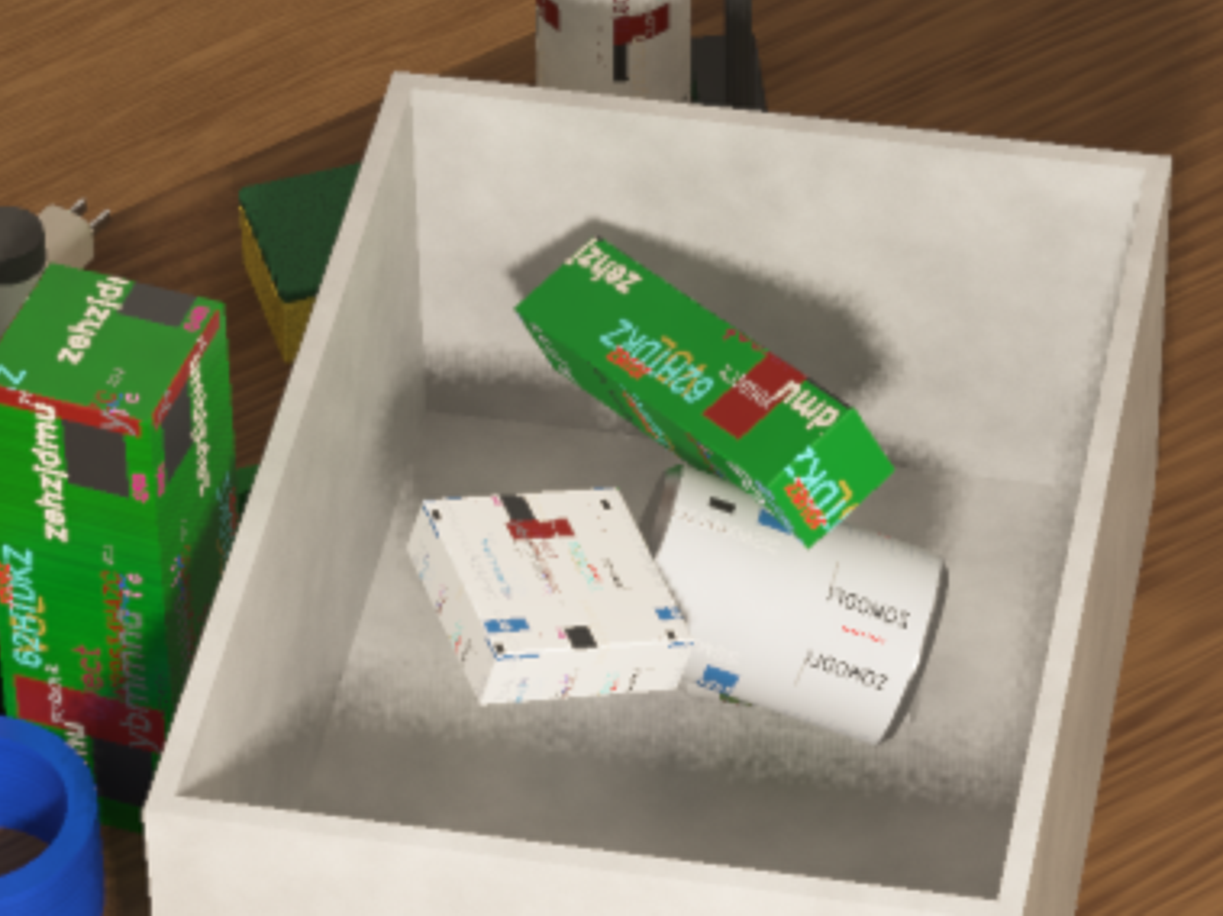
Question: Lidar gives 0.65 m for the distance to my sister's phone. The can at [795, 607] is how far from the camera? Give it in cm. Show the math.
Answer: Real size ≈ 10.4 cm
Endpoints: (656, 563), (927, 657)
Apparent size = √((927 − 656)² + (657 − 563)²) = 287 px
Focal length ≈ 6740 px
Depth = focal length × real size ÷ apparent size = 6740 × 10.4 ÷ 287 = 244.2 cm
